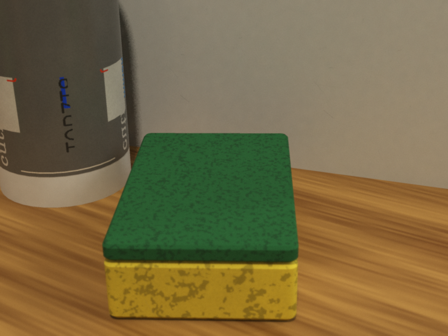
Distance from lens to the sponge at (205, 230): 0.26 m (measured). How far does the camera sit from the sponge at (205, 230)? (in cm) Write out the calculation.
Distance = 26.0 cm (your figure)
There's nothing to calculate: the depth is 26.0 cm.
